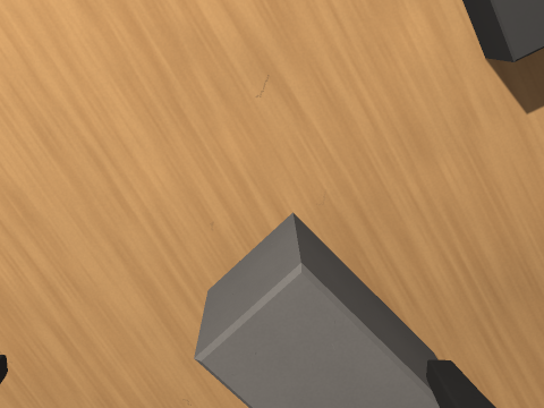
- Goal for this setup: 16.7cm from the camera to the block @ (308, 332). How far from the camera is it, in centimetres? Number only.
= 16.3
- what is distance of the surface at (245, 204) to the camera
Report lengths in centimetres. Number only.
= 20.3
